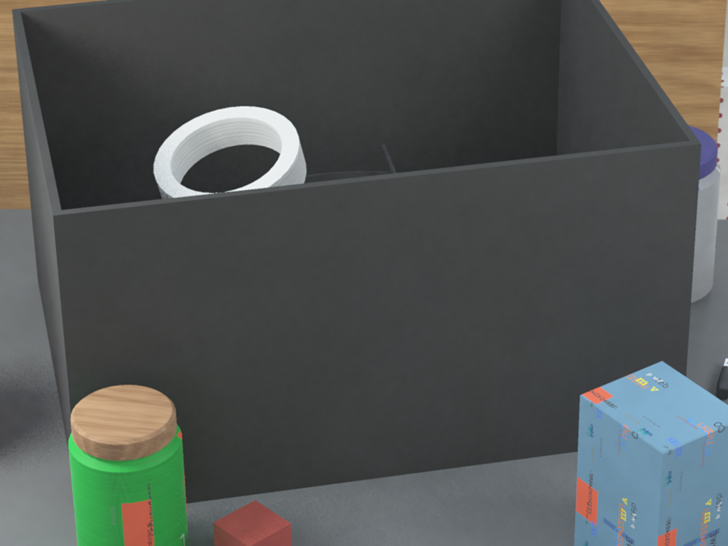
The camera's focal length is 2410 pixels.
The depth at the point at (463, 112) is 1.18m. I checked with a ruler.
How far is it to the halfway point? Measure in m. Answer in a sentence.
That would be 0.59m.
